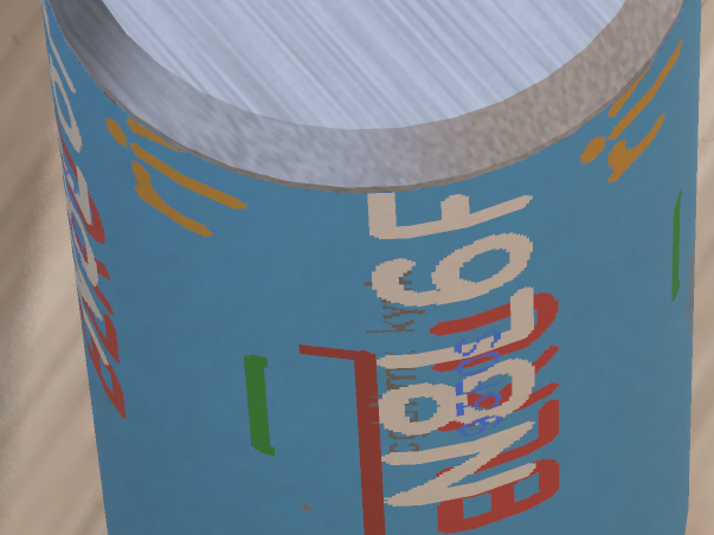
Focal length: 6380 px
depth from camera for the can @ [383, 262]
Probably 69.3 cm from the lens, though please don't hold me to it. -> The can @ [383, 262] sits 62.3 cm from the camera.
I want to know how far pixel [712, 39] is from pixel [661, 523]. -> The direct distance between pixel [712, 39] and pixel [661, 523] works out to 8.5 cm.
